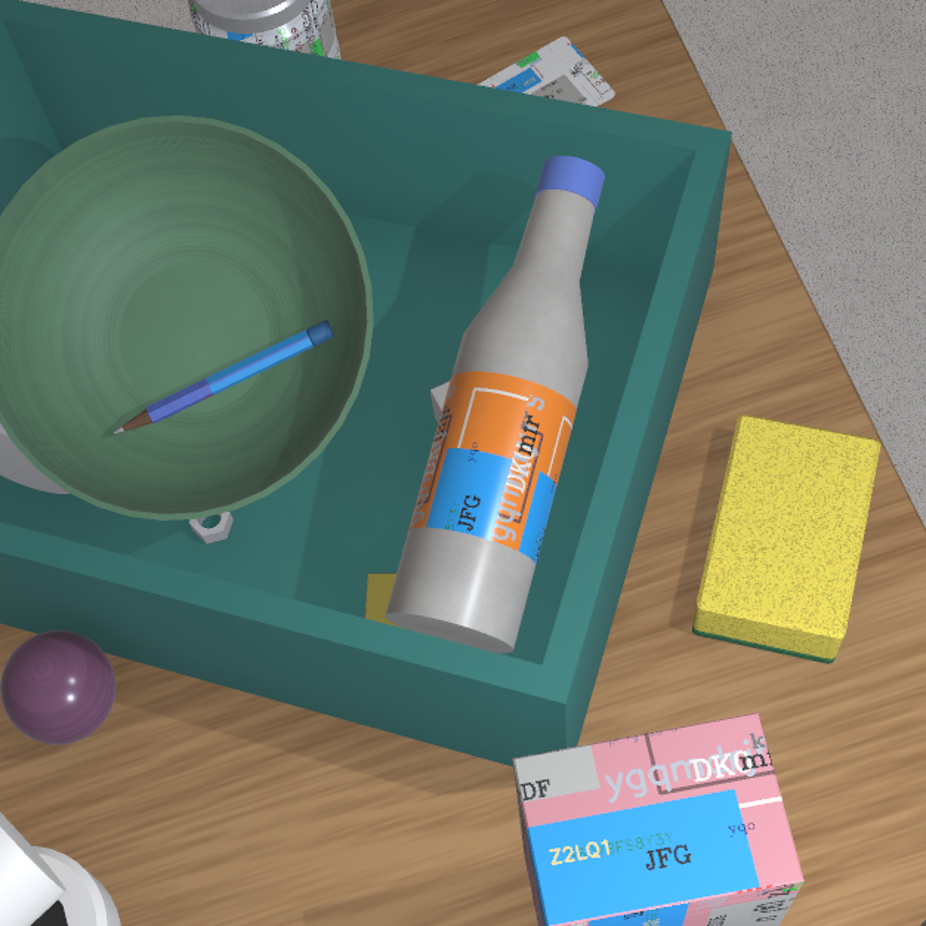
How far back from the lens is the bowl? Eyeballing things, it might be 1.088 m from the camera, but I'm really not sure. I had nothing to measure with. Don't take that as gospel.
I'd say 0.858 m.
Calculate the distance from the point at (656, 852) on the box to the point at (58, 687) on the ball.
My estimate is 0.314 m.
